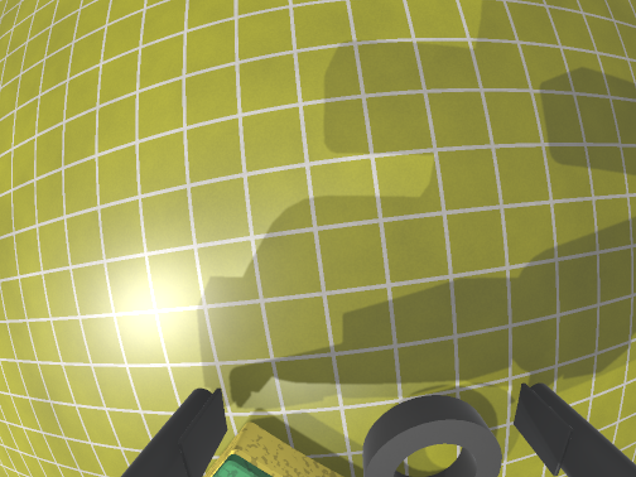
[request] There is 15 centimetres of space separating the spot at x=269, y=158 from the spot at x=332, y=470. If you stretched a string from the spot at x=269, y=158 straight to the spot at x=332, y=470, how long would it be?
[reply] 15 centimetres
